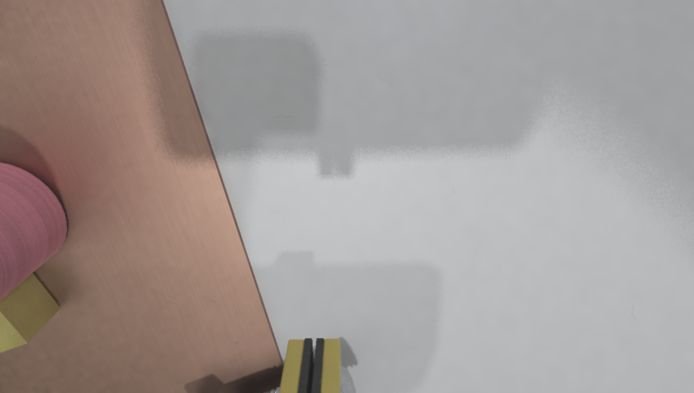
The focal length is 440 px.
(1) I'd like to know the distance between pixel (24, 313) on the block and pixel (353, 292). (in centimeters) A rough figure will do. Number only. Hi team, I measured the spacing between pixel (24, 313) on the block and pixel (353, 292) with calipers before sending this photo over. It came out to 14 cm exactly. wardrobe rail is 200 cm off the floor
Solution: 14
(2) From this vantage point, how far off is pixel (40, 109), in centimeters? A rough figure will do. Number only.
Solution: 16
